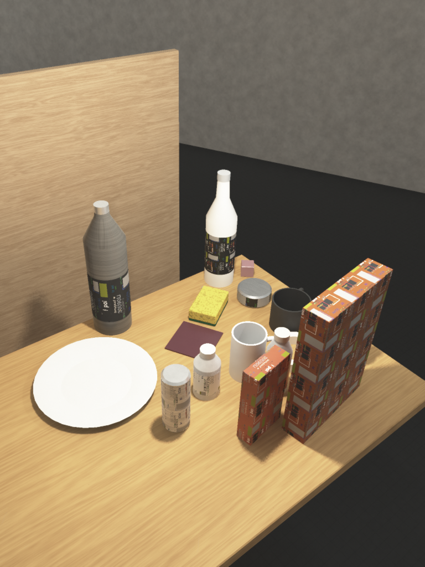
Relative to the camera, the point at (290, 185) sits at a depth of 379.5 centimetres.
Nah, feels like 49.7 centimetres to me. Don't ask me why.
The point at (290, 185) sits 379.5 centimetres from the camera.
